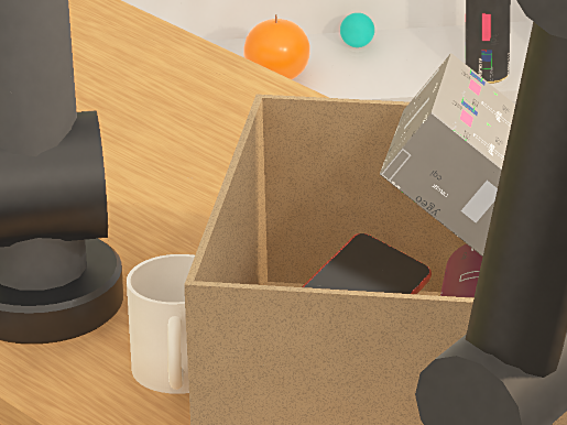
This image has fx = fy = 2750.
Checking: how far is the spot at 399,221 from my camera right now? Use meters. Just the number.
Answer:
2.2
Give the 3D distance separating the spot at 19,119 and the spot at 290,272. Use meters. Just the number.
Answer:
0.27
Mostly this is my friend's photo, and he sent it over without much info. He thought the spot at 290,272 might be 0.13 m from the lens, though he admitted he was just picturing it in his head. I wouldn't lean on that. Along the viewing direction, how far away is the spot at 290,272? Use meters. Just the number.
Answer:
2.24
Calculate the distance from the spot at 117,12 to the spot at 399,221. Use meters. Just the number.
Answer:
0.62
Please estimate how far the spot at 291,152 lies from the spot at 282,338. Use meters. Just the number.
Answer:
0.3
